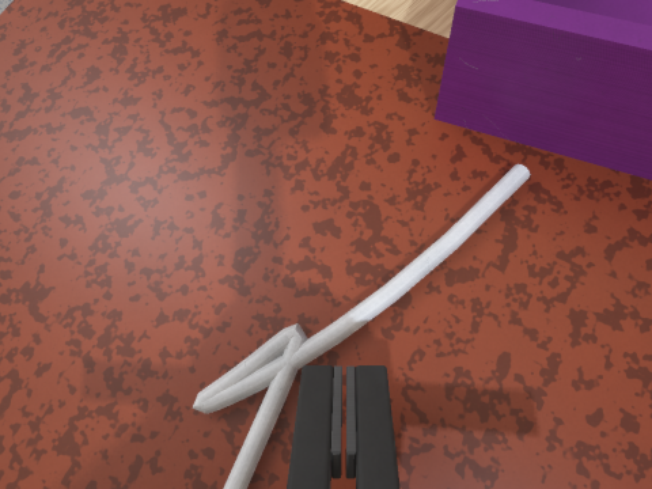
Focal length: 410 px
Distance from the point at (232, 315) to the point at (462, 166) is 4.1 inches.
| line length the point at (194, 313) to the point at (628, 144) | 6.5 inches |
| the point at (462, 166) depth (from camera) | 6.2 inches |
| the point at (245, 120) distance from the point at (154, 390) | 4.4 inches |
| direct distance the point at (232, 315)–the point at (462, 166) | 4.1 inches |
